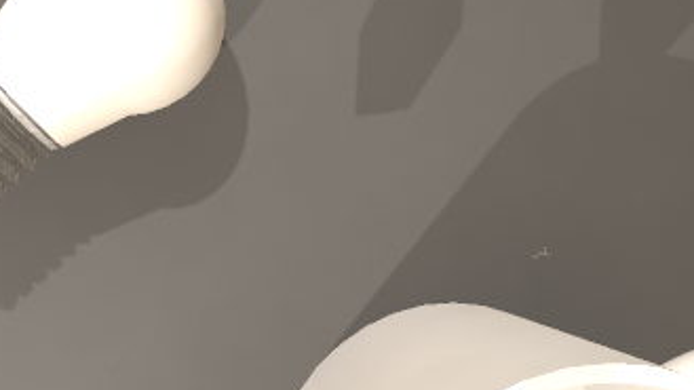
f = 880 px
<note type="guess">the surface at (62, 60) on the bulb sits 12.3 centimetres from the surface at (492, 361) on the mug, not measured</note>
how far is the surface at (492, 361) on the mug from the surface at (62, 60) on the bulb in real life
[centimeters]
A straight line from the surface at (62, 60) on the bulb to the surface at (492, 361) on the mug would be 9.7 centimetres long.
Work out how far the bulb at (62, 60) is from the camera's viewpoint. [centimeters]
The z-distance from the camera to the bulb at (62, 60) is 16.6 centimetres.
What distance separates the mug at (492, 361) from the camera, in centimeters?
Seen from the camera, the mug at (492, 361) lies at a depth of 15.3 centimetres.
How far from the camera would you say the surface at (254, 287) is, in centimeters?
Along the camera's viewing axis, the surface at (254, 287) is 21.1 centimetres out.
